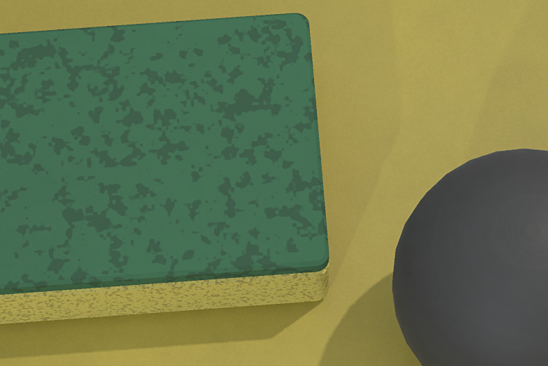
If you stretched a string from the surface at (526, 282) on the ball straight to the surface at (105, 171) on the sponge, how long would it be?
12 cm
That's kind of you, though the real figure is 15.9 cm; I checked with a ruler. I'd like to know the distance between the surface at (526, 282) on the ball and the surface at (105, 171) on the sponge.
15.9 cm
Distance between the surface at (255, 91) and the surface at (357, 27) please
6.6 cm
